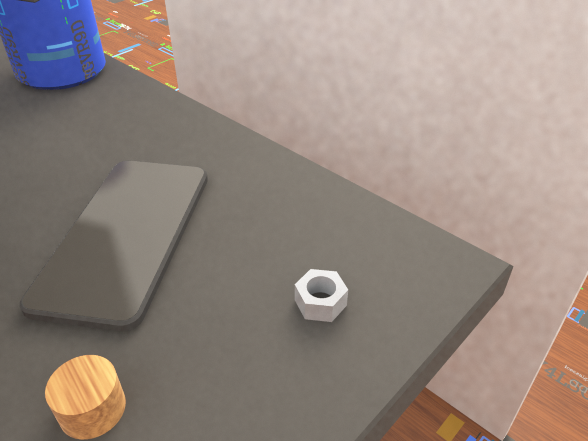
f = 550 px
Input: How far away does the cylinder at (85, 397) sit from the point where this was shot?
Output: I'd say 0.244 m.
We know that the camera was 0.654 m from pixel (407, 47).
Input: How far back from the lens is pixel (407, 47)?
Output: Using the given value, 0.654 m.
